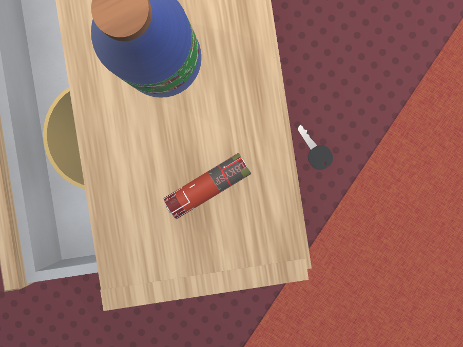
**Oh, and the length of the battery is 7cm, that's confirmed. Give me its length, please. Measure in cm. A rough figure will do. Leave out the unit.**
7

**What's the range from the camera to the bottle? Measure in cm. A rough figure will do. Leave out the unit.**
63

